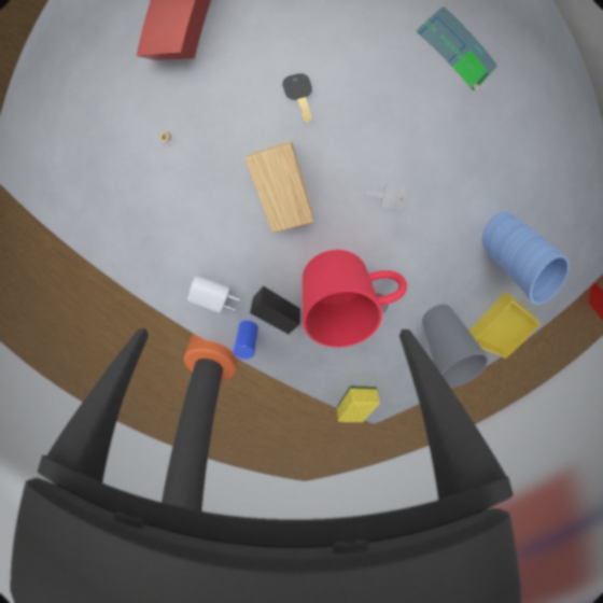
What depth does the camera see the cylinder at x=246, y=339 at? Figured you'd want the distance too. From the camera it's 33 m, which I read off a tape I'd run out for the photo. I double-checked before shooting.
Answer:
Roughly 33.4 cm. The 33 m figure must have the wrong number or unit.
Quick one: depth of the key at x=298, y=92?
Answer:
Estimated at 18 cm.
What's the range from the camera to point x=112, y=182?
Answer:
Approximately 22.4 cm.
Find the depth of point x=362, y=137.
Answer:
21.1 cm from the camera.
